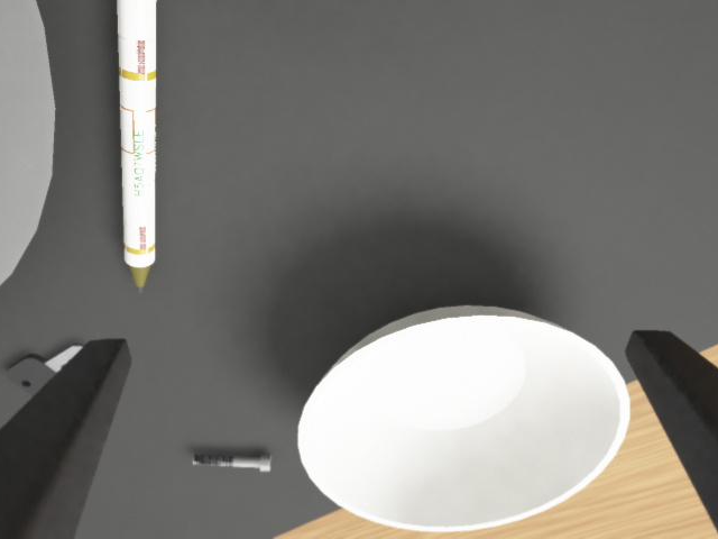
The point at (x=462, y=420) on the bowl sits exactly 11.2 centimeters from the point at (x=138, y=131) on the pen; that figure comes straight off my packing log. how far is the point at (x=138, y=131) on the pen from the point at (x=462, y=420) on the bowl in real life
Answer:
11.2 centimeters.
